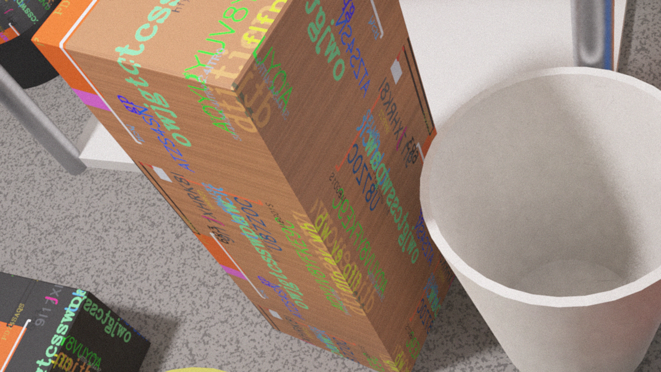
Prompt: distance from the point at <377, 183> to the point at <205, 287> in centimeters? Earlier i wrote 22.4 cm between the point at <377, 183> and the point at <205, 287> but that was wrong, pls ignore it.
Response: 16.1

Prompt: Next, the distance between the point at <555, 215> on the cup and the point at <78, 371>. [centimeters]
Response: 20.9

